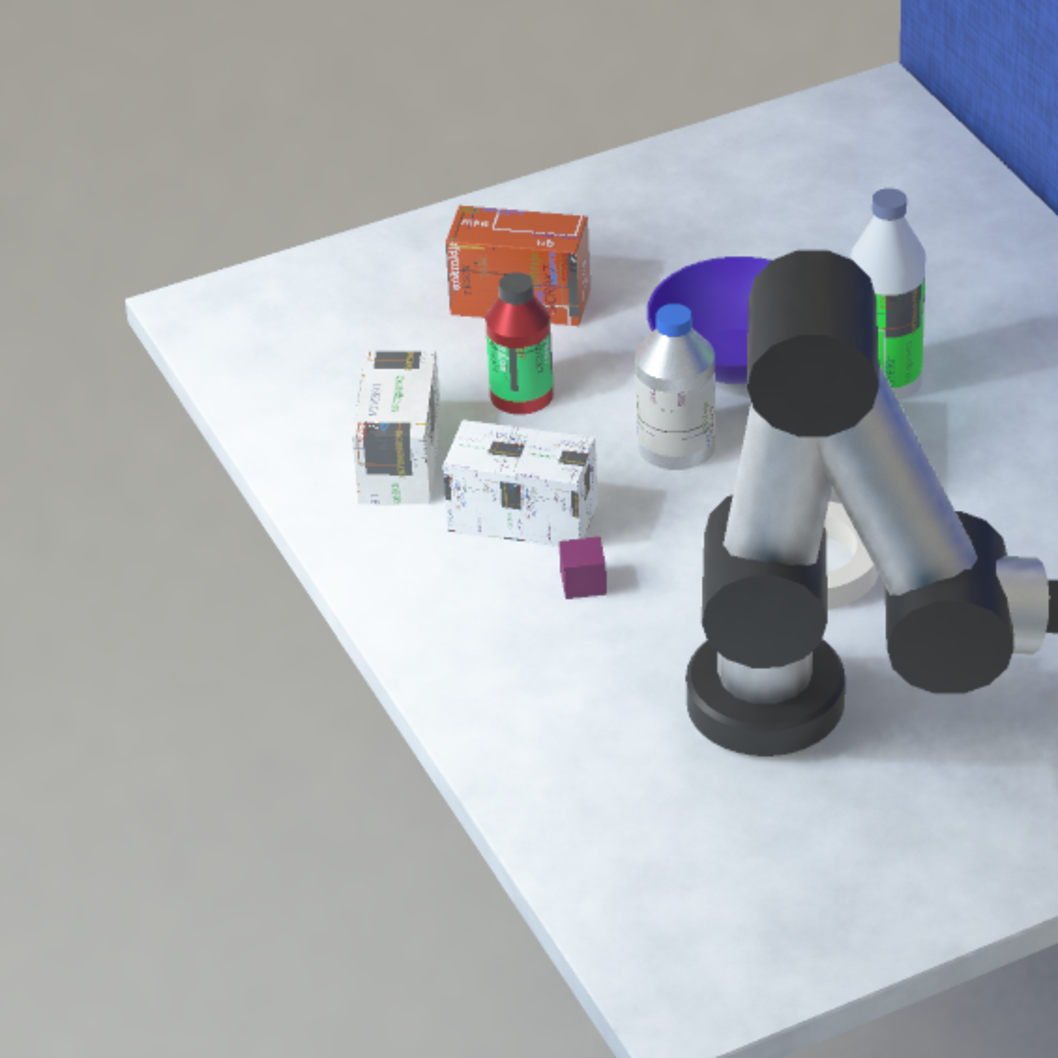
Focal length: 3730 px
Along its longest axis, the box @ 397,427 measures 13 cm.
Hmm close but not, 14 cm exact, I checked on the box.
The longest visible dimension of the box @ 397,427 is 14 cm.
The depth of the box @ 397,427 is 330 cm.
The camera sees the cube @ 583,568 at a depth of 321 cm.
